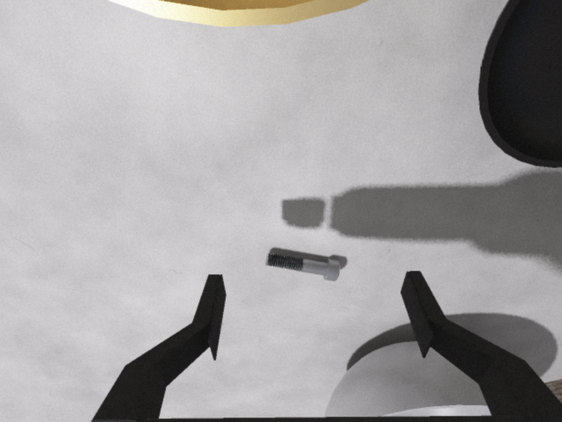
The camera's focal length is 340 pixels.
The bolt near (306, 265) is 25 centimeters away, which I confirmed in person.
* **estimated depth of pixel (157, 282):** 28 centimeters
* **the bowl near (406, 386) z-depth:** 25.1 centimeters
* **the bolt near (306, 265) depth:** 25 centimeters
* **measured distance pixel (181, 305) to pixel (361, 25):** 25.5 centimeters
